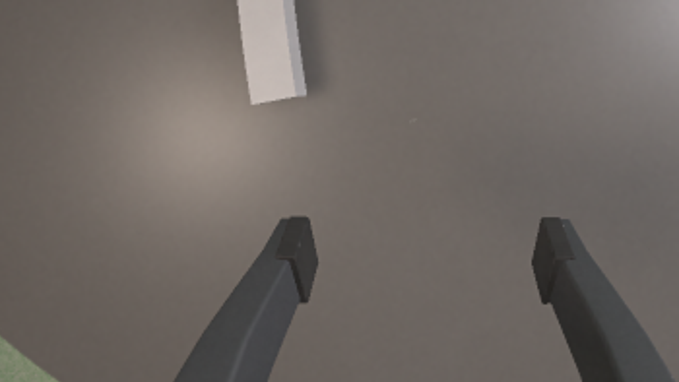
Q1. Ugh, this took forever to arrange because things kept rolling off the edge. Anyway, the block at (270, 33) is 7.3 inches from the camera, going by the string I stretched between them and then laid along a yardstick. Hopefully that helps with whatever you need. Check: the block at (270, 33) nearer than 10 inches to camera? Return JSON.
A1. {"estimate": true}

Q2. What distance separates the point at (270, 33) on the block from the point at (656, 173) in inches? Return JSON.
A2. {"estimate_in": 8.4}

